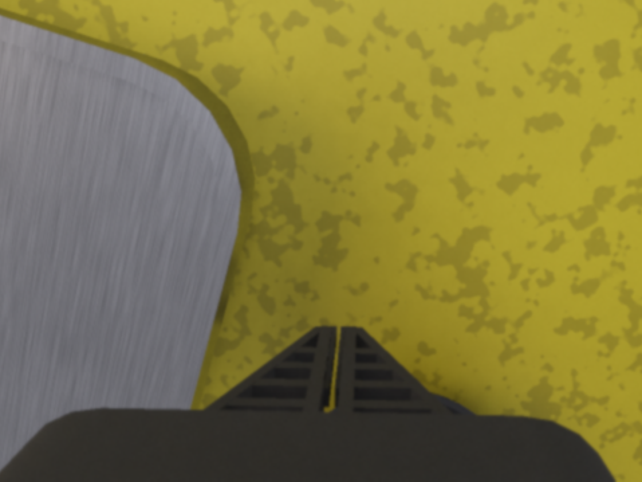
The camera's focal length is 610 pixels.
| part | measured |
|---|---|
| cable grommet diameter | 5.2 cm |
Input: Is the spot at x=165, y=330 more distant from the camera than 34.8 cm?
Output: No.
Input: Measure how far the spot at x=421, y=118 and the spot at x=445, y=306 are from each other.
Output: Approx. 7.9 cm.
